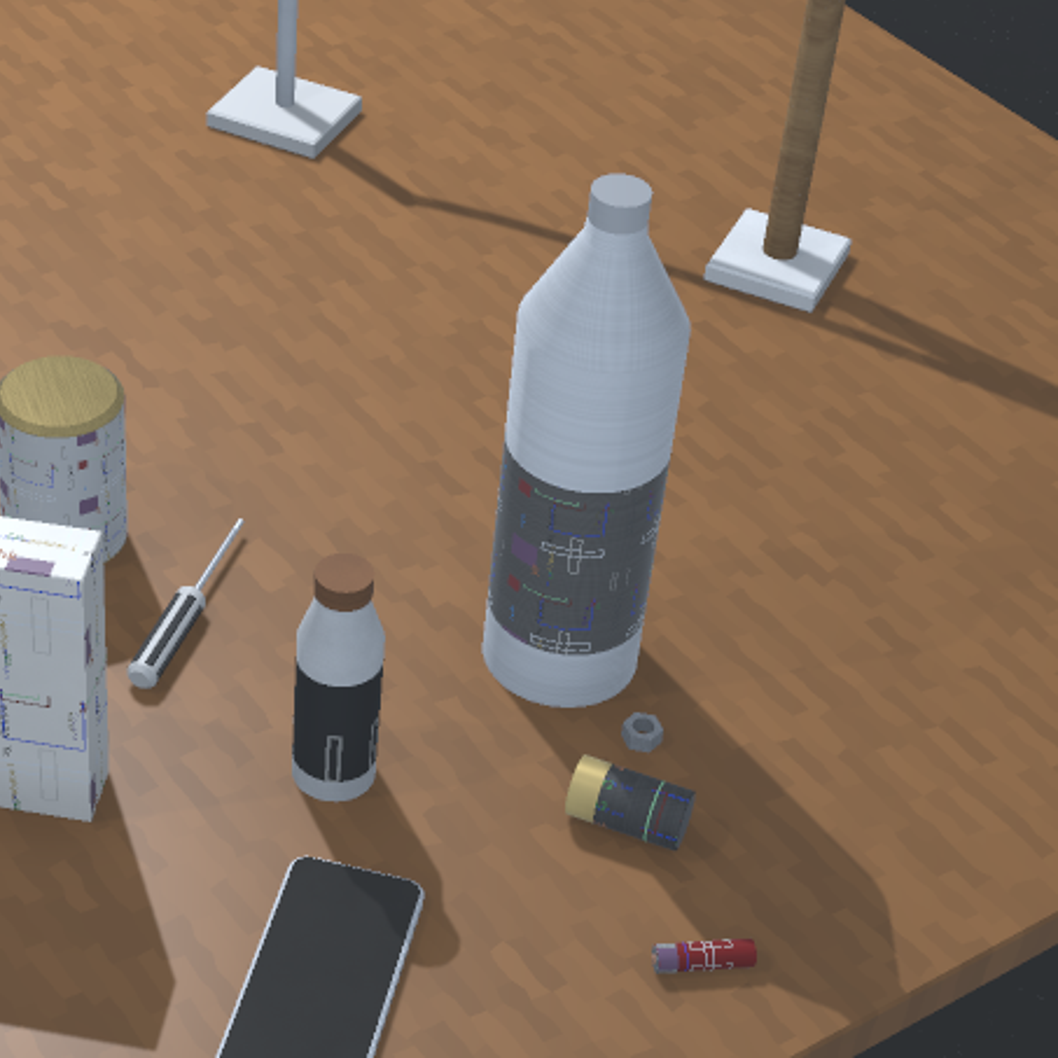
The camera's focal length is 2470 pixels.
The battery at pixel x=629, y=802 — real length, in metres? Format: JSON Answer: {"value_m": 0.06}
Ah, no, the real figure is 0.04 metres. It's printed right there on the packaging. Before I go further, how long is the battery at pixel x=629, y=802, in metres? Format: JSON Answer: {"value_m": 0.04}
